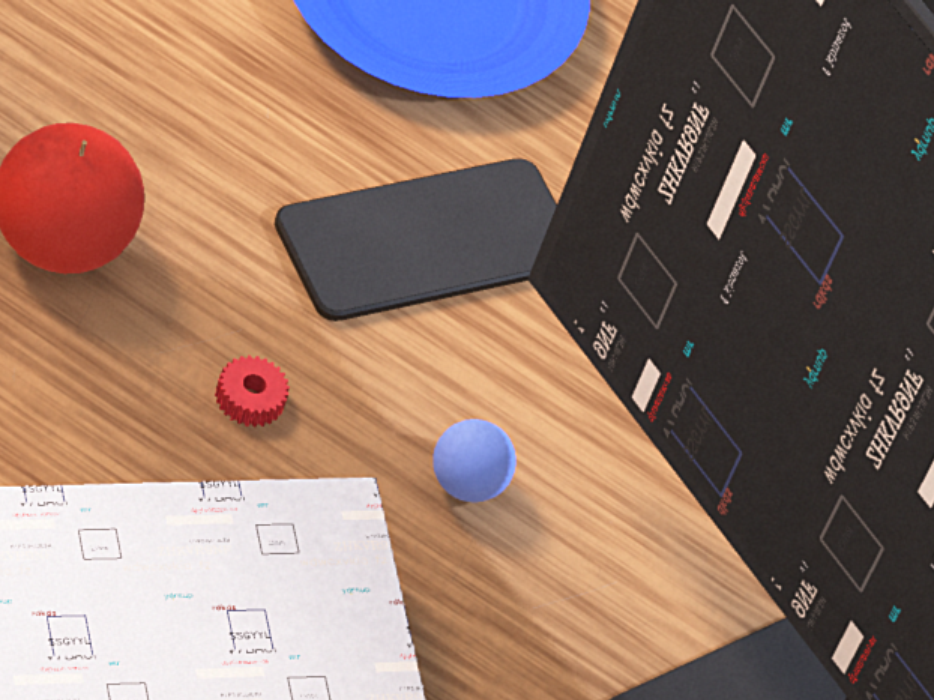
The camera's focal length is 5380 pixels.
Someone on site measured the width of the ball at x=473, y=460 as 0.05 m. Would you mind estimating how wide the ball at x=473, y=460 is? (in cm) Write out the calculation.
Physical size ≈ 5.0 cm (given)
So the width is 5.0 cm.
